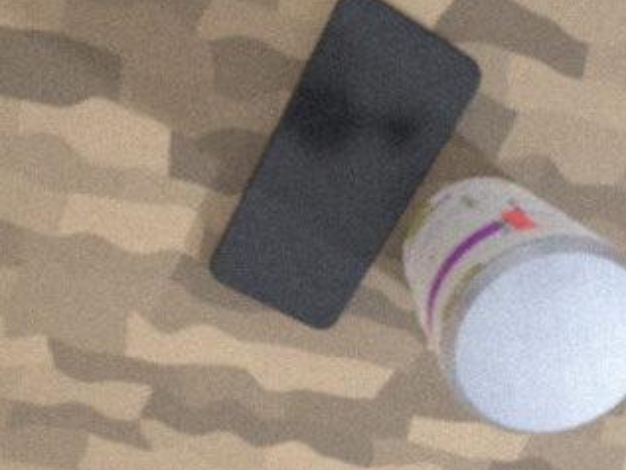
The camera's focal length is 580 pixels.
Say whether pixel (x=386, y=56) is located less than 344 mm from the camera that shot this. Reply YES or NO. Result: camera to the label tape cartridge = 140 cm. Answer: YES
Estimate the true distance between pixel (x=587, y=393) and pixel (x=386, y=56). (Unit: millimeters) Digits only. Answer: 161
